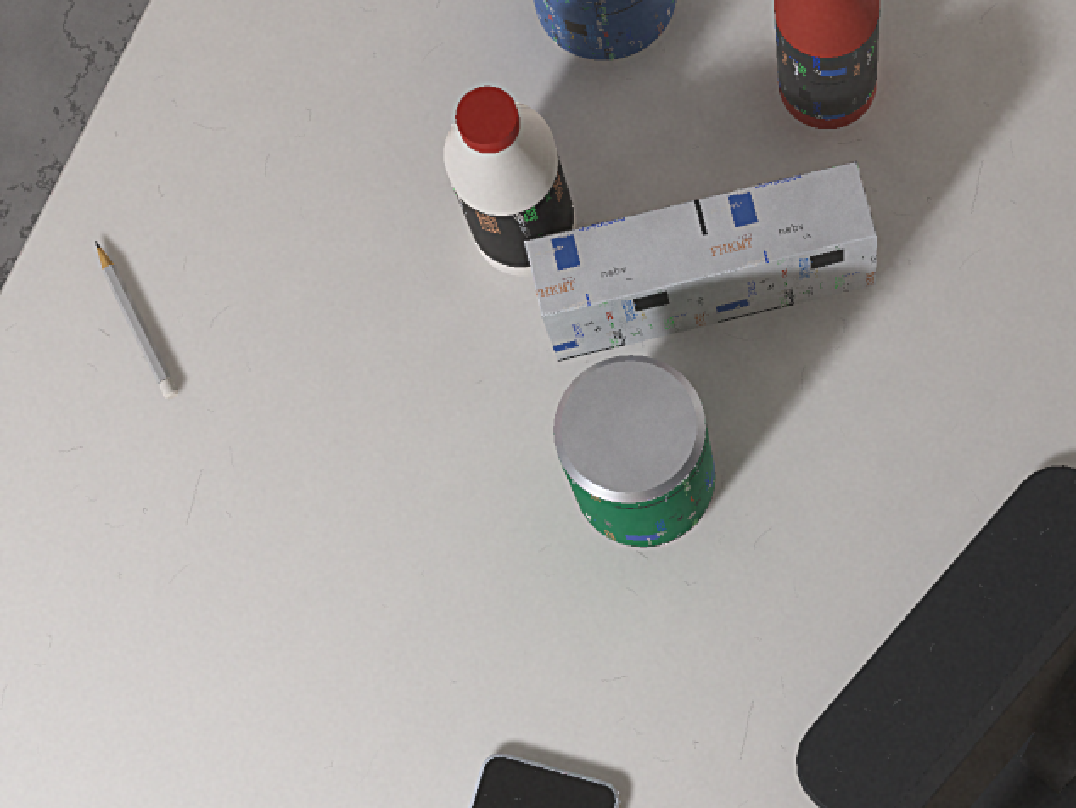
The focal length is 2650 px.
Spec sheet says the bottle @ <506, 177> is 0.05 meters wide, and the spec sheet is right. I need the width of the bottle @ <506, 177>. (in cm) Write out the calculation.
Actual size = 5.0 cm (from the question)
There's nothing to calculate: the width is 5.0 cm.
